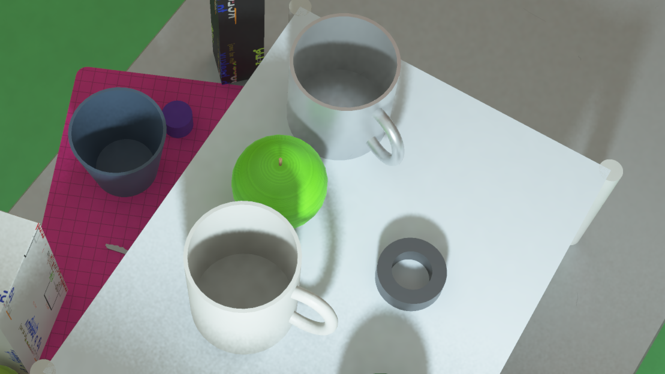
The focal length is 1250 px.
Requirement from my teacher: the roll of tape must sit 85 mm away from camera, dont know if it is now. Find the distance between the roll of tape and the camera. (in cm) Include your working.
Actual span ≈ 5.5 cm
Opposite edges: (377, 261), (442, 287)
Apparent span = √((442 − 377)² + (287 − 261)²) = 70 px
Distance from the camera = focal length × actual span ÷ apparent span = 1250 × 5.5 ÷ 70 = 98.2 cm
